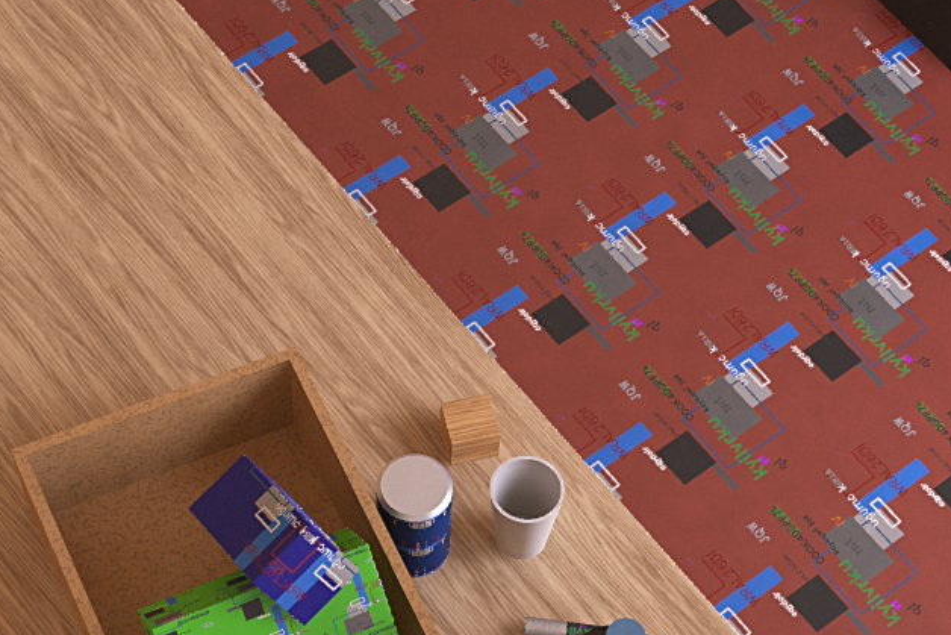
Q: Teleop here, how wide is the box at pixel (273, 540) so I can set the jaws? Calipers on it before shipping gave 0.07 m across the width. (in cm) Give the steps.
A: Physical size ≈ 7.0 cm (given)
There's nothing to calculate: the width is 7.0 cm.
